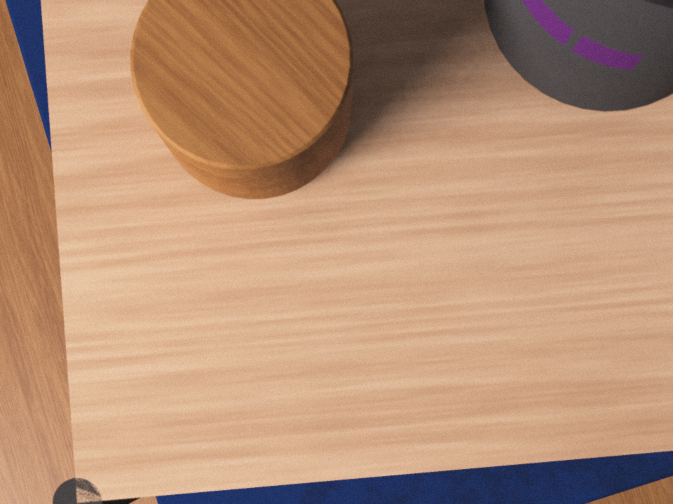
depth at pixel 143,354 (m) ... 0.425
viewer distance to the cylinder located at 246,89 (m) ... 0.371
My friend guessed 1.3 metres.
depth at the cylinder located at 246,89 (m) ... 0.371
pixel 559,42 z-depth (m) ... 0.374
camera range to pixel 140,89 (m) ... 0.371
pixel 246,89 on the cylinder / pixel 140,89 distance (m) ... 0.025
